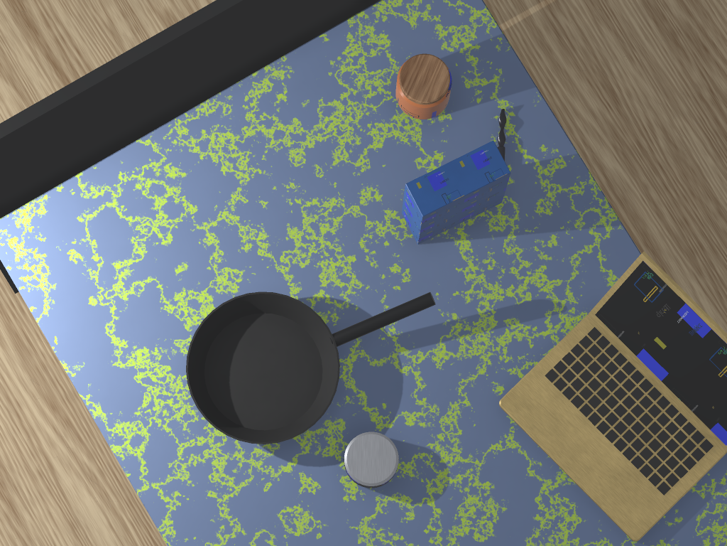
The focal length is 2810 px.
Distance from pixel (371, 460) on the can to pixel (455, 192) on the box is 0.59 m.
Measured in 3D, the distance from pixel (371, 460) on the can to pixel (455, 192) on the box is 0.59 m.
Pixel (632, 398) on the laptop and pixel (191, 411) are 0.92 m apart.
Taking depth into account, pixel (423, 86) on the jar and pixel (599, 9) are 1.14 m apart.
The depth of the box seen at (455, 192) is 5.63 m.
